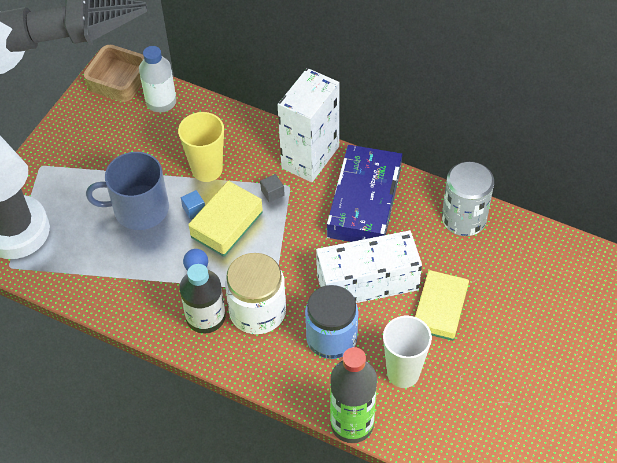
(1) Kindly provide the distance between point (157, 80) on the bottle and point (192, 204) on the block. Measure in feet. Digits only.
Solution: 0.8
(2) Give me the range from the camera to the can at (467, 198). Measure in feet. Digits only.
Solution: 5.7
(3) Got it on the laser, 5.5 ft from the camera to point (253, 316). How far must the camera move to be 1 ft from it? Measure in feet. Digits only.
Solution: 4.5
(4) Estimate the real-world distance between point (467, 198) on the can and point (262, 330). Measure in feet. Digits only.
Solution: 1.2
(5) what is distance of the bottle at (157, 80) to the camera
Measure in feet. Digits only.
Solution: 6.3
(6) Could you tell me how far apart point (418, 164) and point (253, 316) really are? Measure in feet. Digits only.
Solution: 2.3
